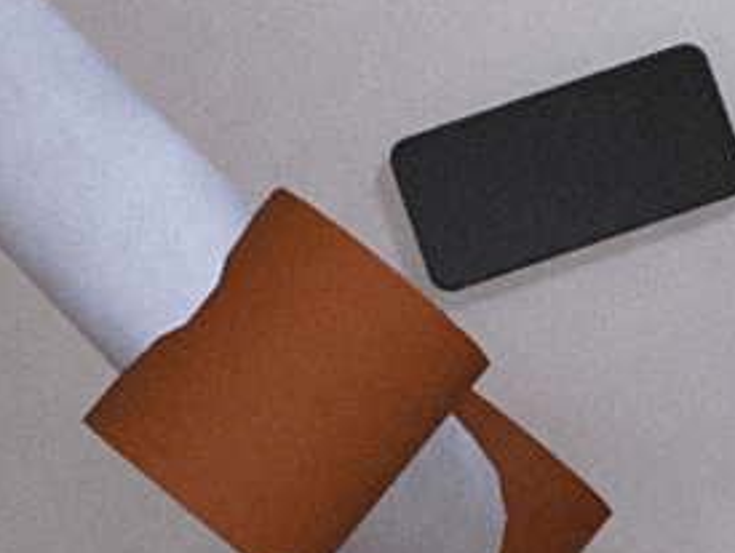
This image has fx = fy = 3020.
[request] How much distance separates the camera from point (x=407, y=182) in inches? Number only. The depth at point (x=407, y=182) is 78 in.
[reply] 78
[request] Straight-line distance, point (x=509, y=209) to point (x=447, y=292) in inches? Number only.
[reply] 2.7
